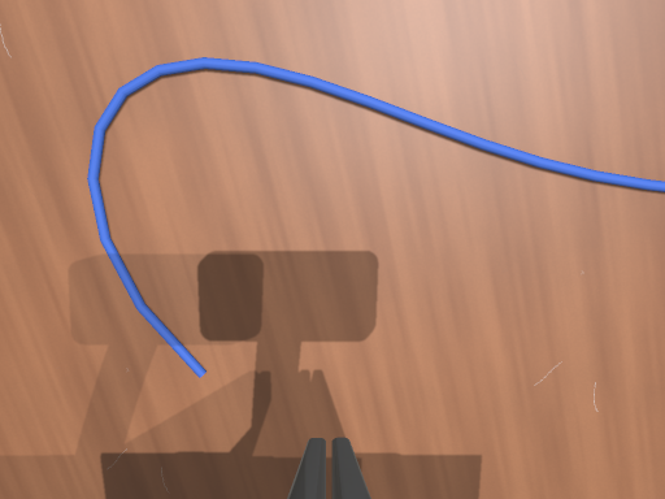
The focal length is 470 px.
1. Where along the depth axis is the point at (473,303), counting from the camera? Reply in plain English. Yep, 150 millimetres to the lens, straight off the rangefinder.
No need to estimate: it's 150 millimetres.
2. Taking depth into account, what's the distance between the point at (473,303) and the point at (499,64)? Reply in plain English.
It comes to 72 millimetres.
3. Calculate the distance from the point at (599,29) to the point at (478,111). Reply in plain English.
I get 39 millimetres.
